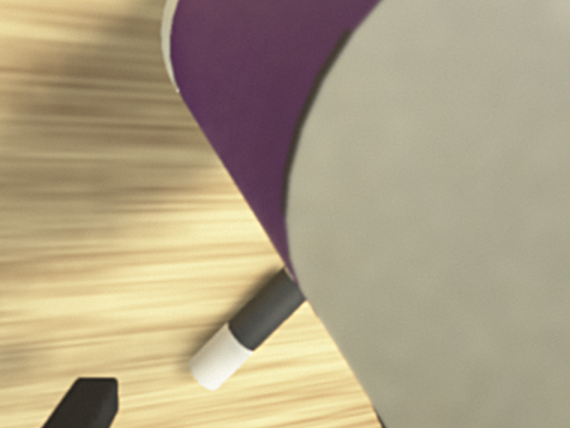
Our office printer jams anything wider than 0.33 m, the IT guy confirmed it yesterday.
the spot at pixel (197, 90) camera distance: 0.084 m
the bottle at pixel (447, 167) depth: 0.029 m
